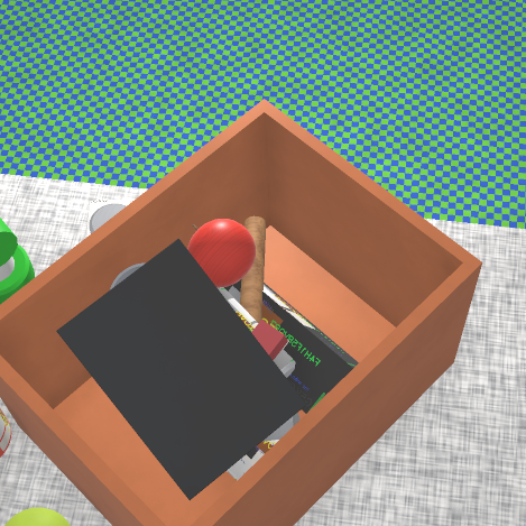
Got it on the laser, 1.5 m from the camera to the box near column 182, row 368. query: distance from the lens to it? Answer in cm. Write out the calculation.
Depth ~ 150.0 cm, as given
So the depth is 150.0 cm.
